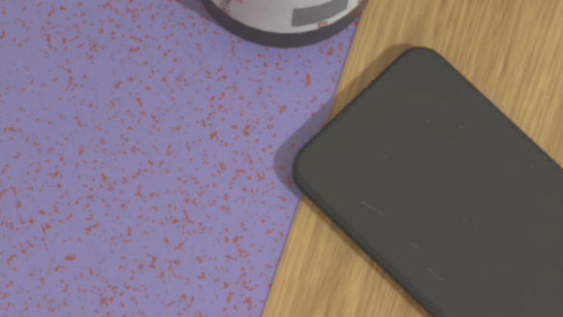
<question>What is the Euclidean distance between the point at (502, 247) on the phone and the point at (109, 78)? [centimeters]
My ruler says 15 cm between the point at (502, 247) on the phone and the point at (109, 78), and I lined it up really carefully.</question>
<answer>15 centimeters</answer>
